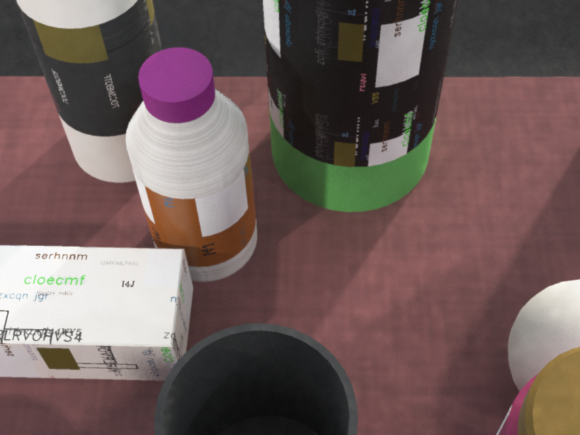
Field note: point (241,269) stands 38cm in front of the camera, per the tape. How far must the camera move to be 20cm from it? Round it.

18cm.

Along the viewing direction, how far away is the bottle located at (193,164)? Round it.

About 31cm.

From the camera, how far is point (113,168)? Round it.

About 40cm.

